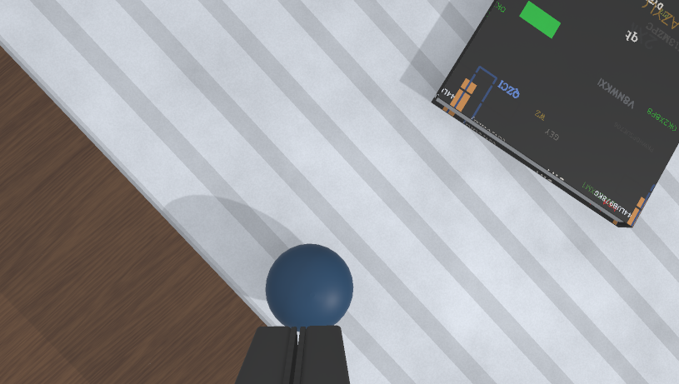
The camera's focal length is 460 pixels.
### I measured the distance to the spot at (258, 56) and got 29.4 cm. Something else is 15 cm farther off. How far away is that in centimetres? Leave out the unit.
44.4

